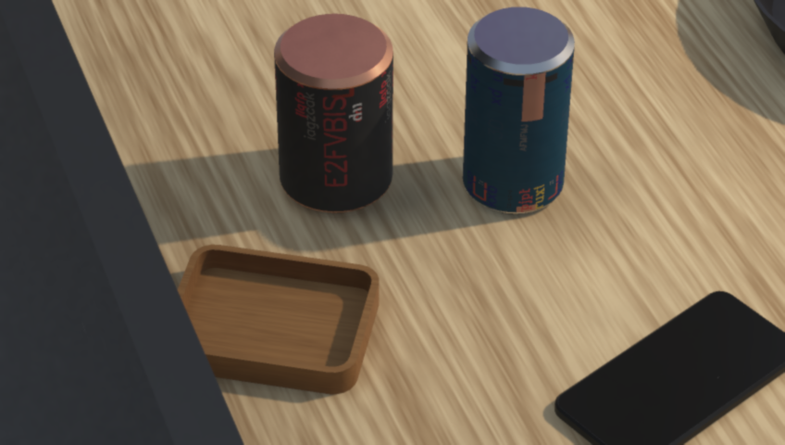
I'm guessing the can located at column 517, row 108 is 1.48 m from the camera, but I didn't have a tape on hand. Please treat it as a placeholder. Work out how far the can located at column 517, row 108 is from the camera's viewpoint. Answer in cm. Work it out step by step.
Actual span ≈ 13.2 cm
Opposite edges: (508, 212), (523, 8)
Span in the image = √((523 − 508)² + (212 − 8)²) = 205 px
Focal length ≈ 2130 px
Distance from the camera = focal length × actual span ÷ span in the image = 2130 × 13.2 ÷ 205 = 137.2 cm
